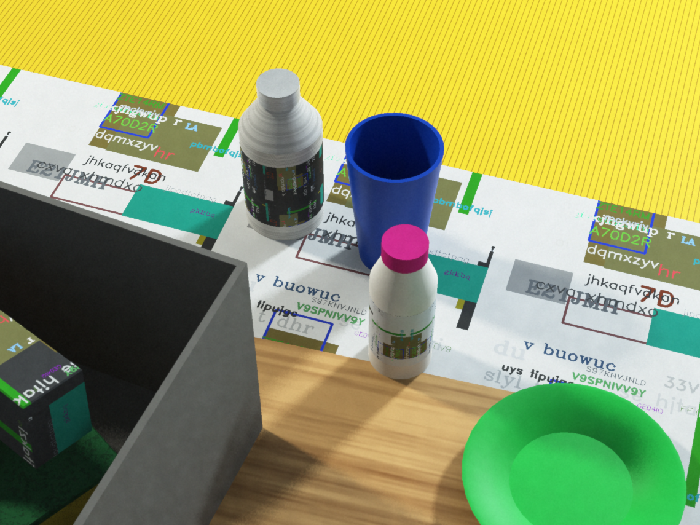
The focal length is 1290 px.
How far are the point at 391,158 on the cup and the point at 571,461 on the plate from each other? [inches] Somewhere around 9.9 inches.
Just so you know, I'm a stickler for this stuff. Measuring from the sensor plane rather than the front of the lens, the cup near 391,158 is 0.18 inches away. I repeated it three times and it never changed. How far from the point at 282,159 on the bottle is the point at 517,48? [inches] Looks like 47.3 inches.
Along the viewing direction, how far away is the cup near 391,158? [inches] I think there's been a mix-up: it looks like 36.4 inches, not 0.18 inches.
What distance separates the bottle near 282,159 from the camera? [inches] About 35.5 inches from the camera.
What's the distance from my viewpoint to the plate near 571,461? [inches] 32.9 inches from the camera.
